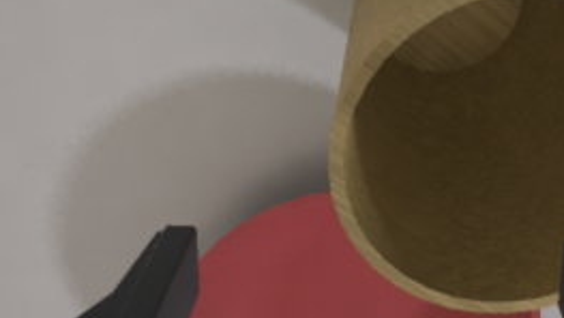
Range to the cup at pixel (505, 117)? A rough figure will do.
~0.23 m
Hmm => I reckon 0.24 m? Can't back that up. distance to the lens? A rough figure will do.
~0.23 m
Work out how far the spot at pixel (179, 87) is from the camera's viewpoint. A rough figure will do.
~0.27 m
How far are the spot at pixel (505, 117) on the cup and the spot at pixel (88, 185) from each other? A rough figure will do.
~0.14 m
